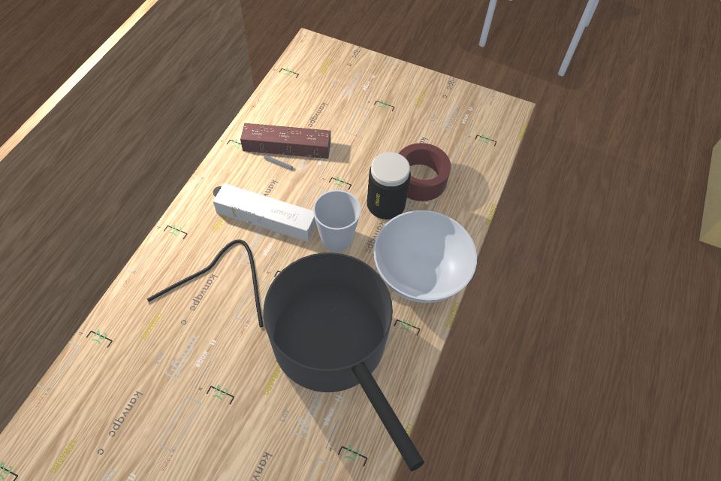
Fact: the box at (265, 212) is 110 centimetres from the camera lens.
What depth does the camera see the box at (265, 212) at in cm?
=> 110 centimeters
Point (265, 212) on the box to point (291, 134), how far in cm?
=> 19.8 centimeters
